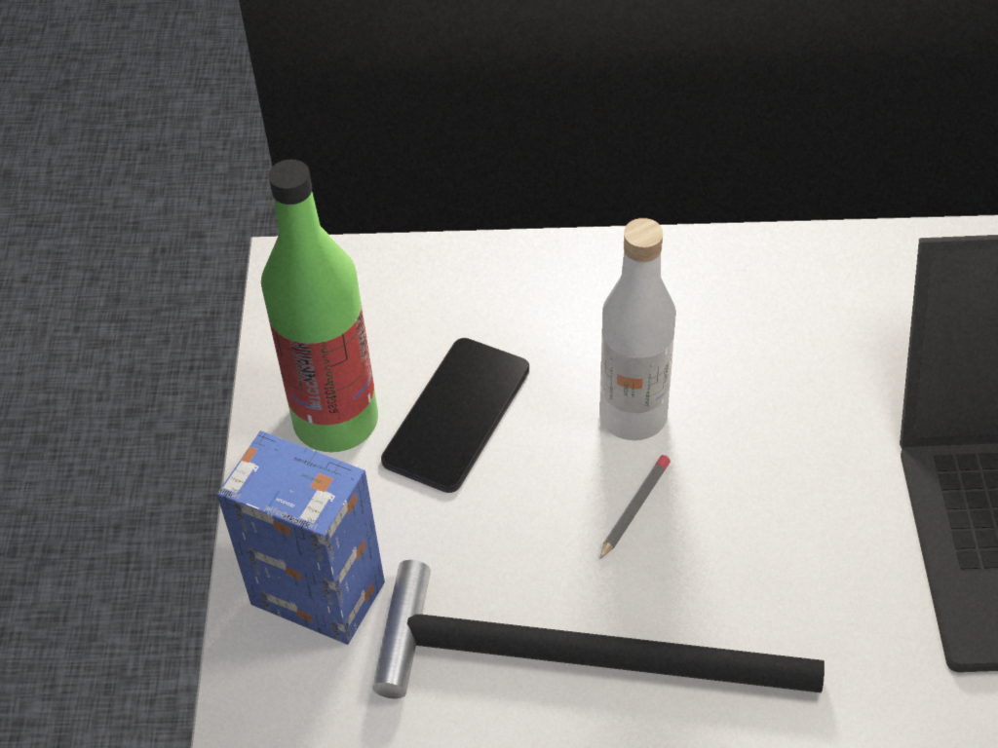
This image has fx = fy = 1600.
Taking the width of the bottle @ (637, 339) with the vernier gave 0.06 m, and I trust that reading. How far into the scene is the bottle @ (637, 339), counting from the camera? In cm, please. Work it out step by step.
Physical size ≈ 6.0 cm (as stated)
Endpoints: (601, 326), (674, 331)
Size in the image = √((674 - 601)² + (331 - 326)²) = 73 px
Distance = focal length × physical size / size in the image = 1600 × 6.0 / 73 = 131.5 cm
